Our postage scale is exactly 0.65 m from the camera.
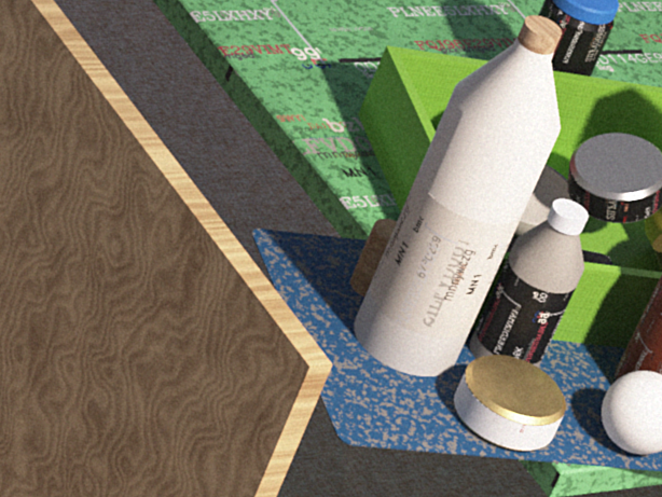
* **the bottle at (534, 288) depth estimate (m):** 2.84
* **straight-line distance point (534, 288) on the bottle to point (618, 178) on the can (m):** 0.24
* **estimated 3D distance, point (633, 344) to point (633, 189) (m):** 0.18
